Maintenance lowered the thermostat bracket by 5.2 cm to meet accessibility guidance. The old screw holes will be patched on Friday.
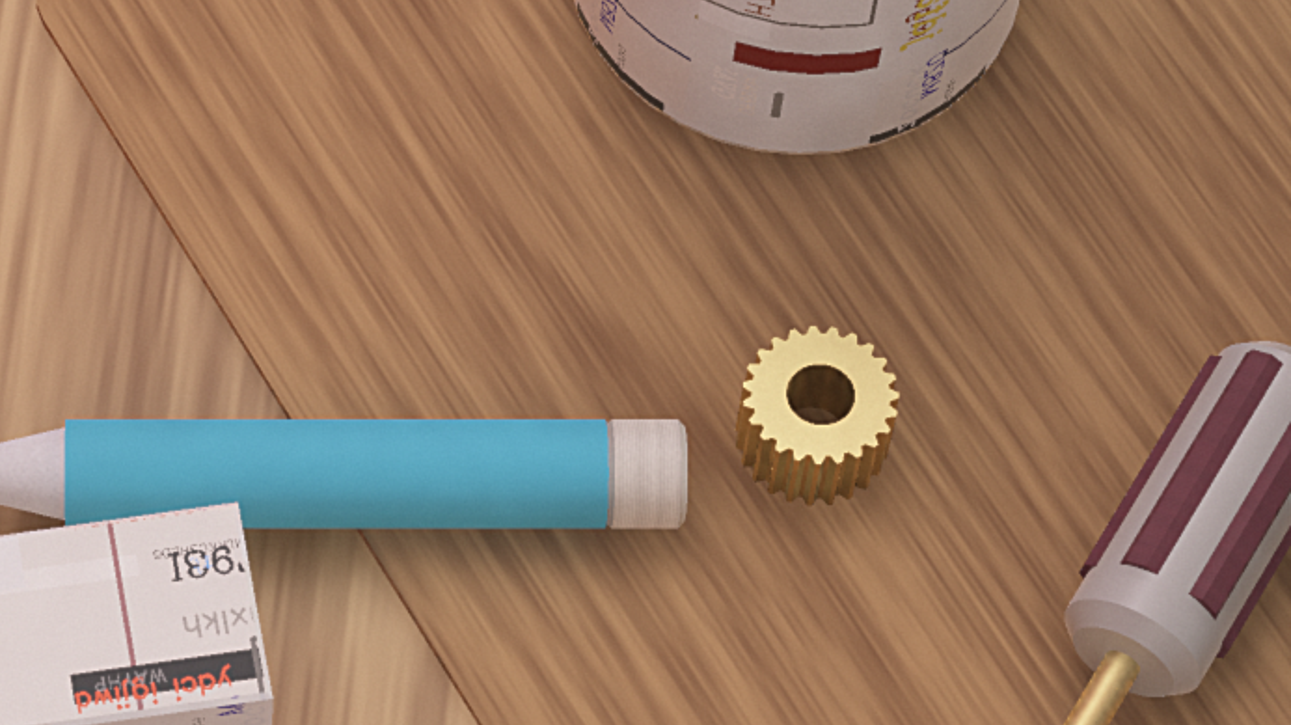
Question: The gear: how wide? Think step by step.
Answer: Distance from the camera ≈ 92.6 cm
Edges: (742, 399), (891, 433)
Size in the image = √((891 − 742)² + (433 − 399)²) = 153 px
Focal length ≈ 5980 px
Real size = distance from the camera × size in the image ÷ focal length = 92.6 × 153 ÷ 5980 = 2.4 cm
